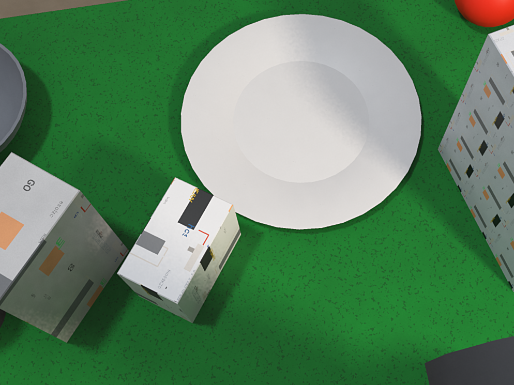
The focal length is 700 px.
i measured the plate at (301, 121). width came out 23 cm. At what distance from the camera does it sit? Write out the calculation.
Real size ≈ 23.0 cm (your figure)
Endpoints: (181, 121), (421, 121)
Size in pixels = 421 − 181 = 240 px
Depth = focal length × real size ÷ size in pixels = 700 × 23.0 ÷ 240 = 67.1 cm
